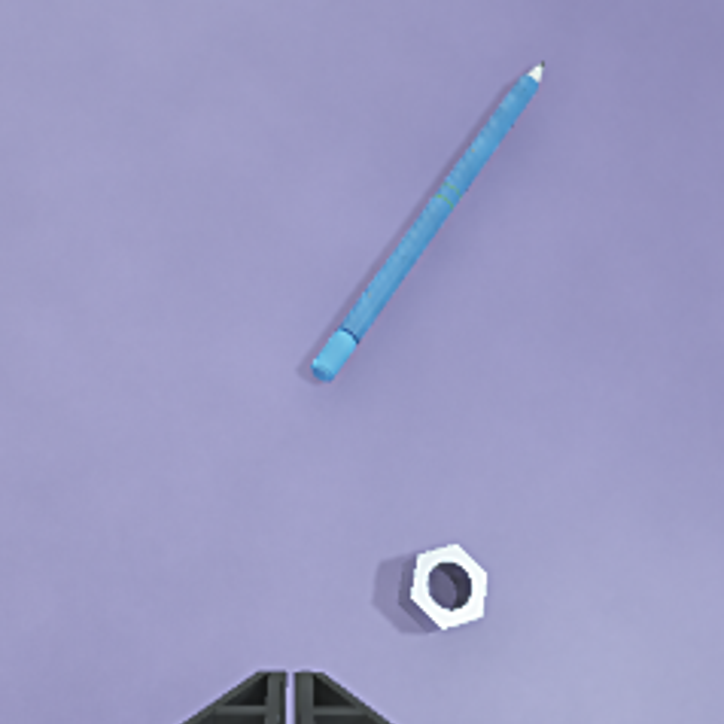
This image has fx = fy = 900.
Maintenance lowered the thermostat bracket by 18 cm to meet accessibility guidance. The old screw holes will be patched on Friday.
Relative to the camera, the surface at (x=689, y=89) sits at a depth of 34 cm.
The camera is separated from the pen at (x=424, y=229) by 27 cm.
